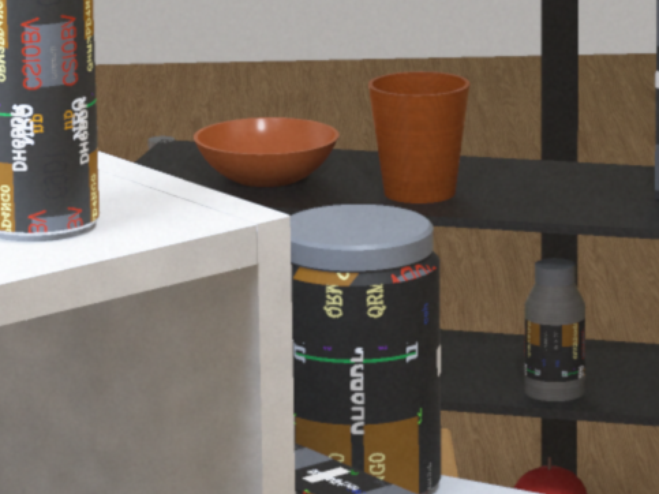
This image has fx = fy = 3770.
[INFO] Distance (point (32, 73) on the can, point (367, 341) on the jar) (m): 0.44
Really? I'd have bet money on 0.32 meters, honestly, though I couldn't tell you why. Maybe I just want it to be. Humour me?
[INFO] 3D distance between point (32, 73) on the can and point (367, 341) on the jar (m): 0.44
